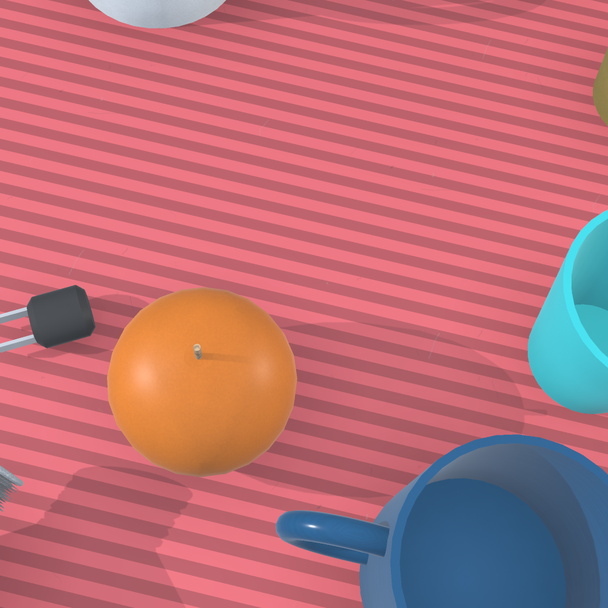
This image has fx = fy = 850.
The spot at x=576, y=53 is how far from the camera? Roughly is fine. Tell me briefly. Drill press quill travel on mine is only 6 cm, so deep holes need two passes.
Its depth is about 43 cm.
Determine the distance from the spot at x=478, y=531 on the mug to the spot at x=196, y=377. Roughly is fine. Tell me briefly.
Approximately 14 cm.
